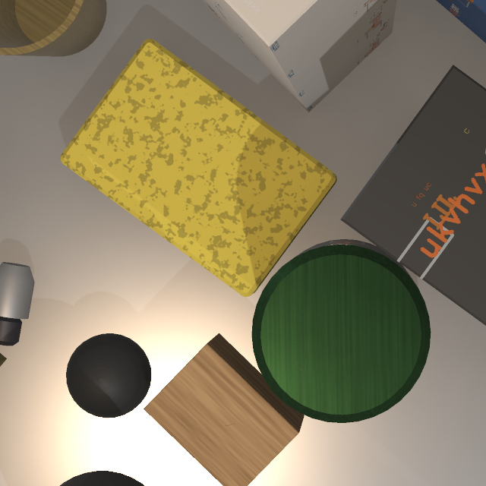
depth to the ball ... 66.9cm
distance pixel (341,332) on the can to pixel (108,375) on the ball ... 13.2cm
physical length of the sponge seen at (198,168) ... 11.1cm
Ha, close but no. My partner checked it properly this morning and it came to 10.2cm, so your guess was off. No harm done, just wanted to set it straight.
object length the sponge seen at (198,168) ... 10.2cm
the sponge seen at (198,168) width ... 6.5cm
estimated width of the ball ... 3.6cm
